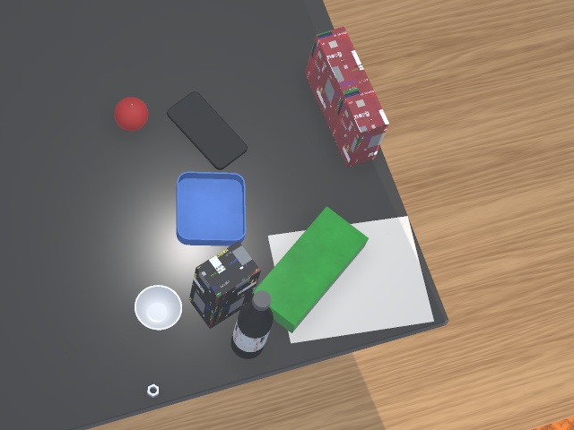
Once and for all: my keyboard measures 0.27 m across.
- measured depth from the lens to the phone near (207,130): 2.95 m.
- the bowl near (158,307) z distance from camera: 2.8 m.
